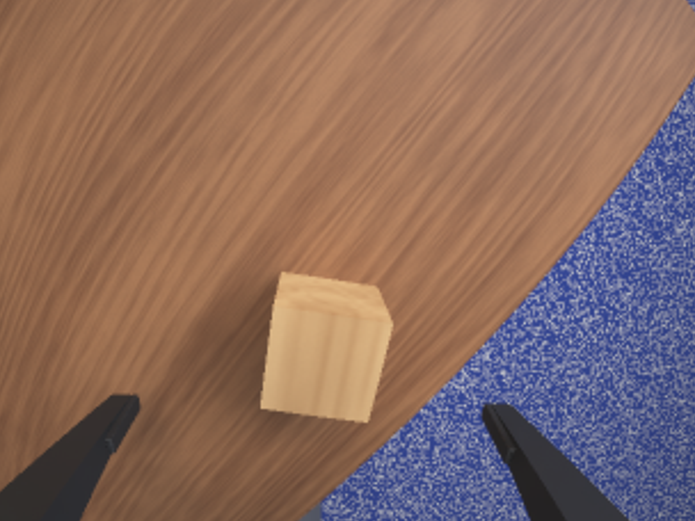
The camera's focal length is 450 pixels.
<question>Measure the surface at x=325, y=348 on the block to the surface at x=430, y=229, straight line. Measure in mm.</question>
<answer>39 mm.</answer>
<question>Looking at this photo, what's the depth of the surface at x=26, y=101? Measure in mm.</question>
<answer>87 mm.</answer>
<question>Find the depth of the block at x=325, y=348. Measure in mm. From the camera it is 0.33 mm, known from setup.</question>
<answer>I think there's been a mix-up: it looks like 85 mm, not 0.33 mm.</answer>
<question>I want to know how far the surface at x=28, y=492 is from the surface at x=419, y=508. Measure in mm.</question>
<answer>1183 mm.</answer>
